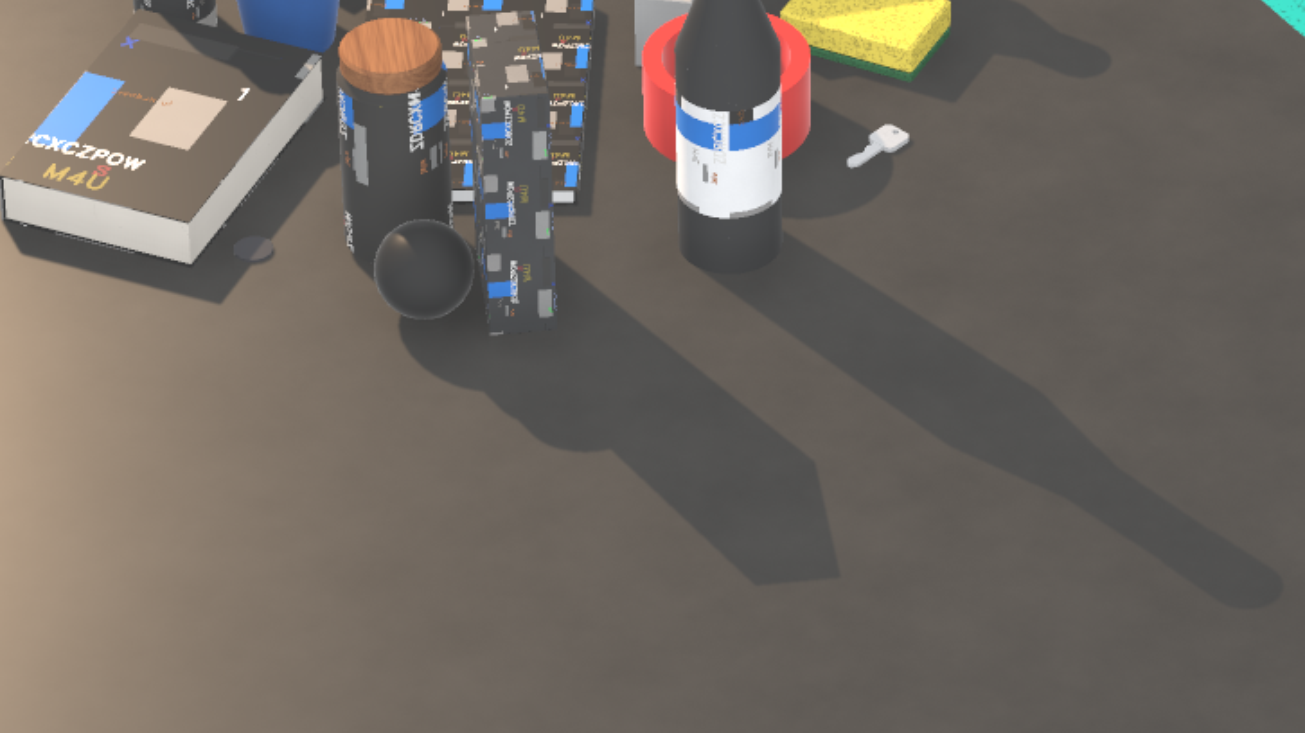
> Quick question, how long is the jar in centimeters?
Around 12 cm.
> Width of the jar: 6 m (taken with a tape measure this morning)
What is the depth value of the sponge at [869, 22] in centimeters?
Around 413 cm.
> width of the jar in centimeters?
I think there's been a mix-up: it looks like 6 cm, not 6 m.
